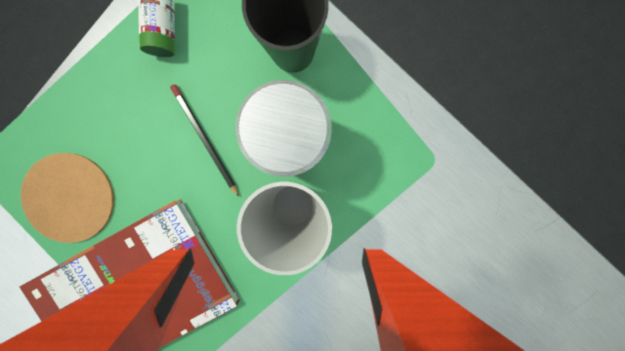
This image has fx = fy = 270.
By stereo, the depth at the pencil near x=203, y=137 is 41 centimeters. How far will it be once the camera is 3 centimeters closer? It works out to 38 centimeters.
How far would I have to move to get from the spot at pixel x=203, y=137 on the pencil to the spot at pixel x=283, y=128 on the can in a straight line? It comes to 19.2 centimeters.
